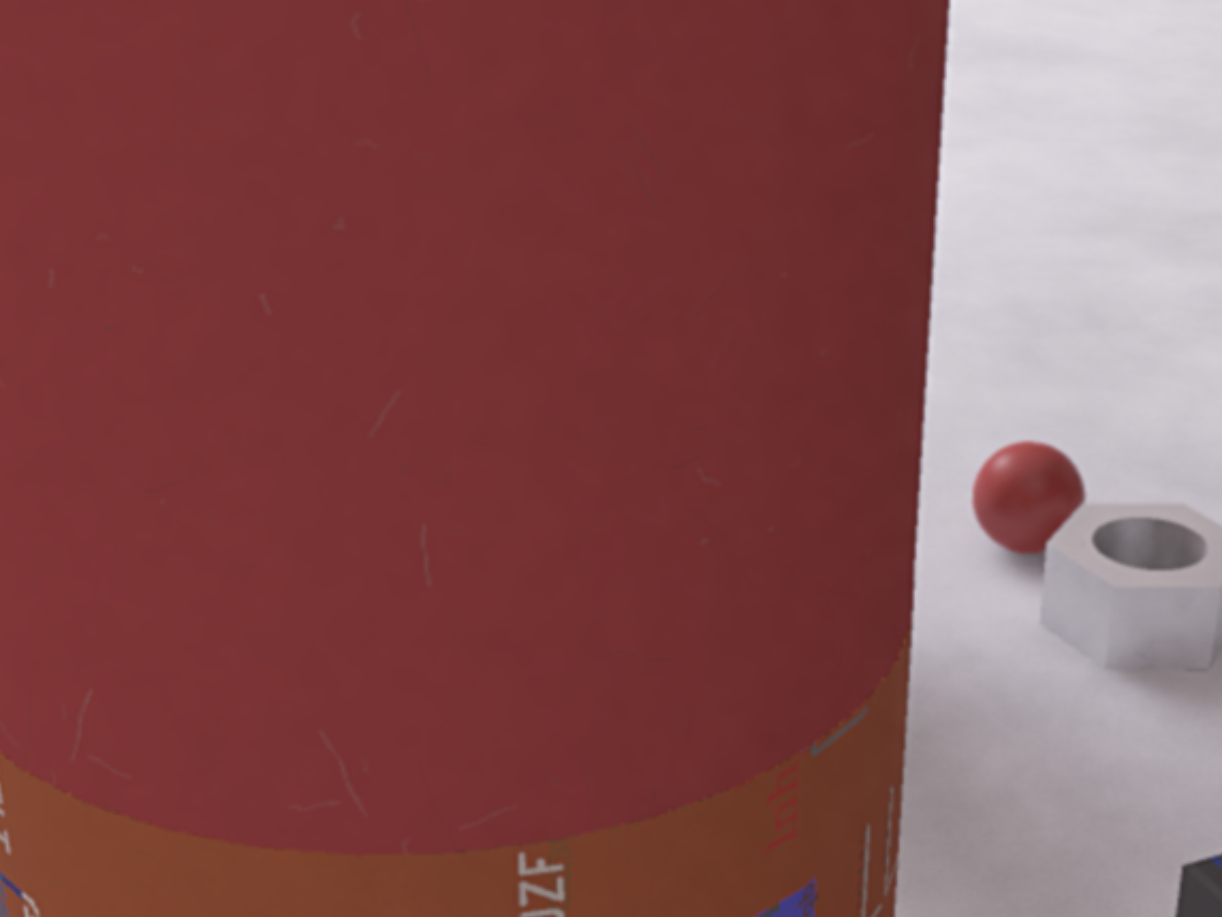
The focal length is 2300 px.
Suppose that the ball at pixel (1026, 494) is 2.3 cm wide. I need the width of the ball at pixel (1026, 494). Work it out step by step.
Actual size ≈ 2.3 cm (your figure)
So the width is 2.3 cm.
